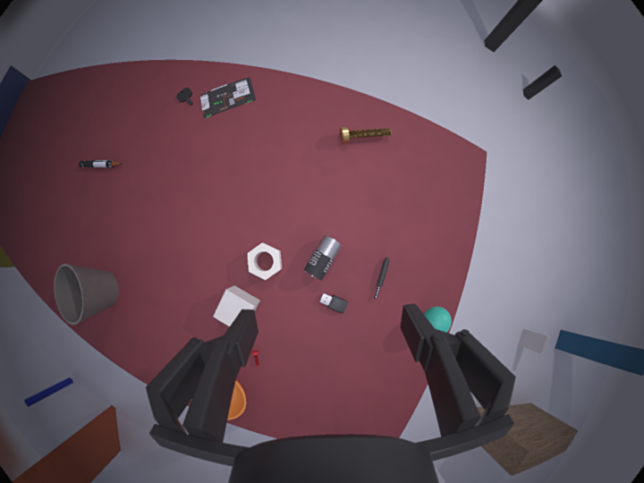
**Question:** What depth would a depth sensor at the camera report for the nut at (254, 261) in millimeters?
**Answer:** 289 mm

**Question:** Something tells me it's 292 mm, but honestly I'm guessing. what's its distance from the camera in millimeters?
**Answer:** 289 mm

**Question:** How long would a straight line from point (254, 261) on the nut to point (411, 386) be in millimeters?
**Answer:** 295 mm

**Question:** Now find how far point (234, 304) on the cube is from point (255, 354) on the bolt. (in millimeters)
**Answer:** 81 mm

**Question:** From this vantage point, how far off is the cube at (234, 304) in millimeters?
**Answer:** 263 mm

